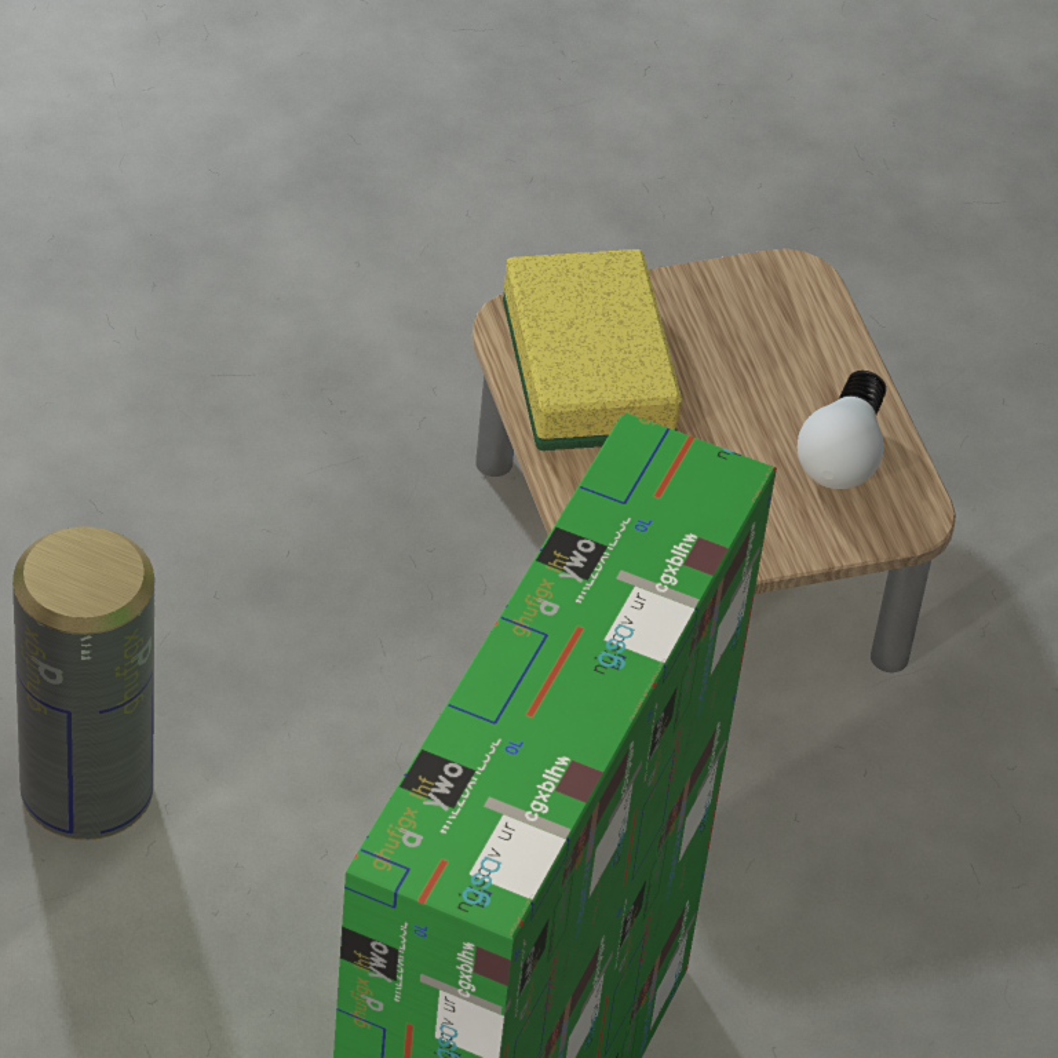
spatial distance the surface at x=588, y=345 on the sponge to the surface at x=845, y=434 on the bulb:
11 centimetres
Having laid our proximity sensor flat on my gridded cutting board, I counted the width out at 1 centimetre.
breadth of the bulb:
3 centimetres
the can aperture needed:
5 centimetres
